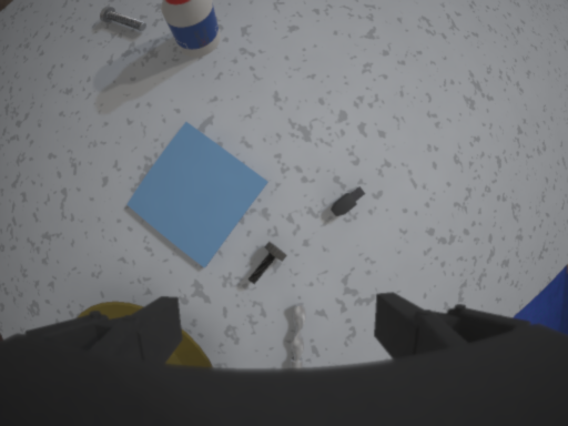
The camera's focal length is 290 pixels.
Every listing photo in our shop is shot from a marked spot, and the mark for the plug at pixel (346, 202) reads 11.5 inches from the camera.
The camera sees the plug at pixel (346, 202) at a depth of 11.5 inches.
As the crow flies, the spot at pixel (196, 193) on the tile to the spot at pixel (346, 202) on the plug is 6 inches.
